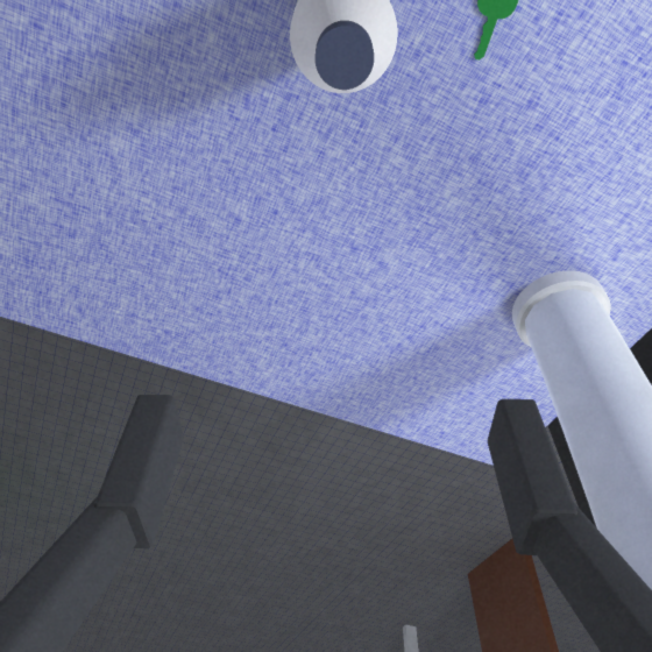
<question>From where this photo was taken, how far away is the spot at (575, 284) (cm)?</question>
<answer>52.2</answer>
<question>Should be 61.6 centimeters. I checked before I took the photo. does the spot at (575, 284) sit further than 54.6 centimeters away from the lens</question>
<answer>yep</answer>
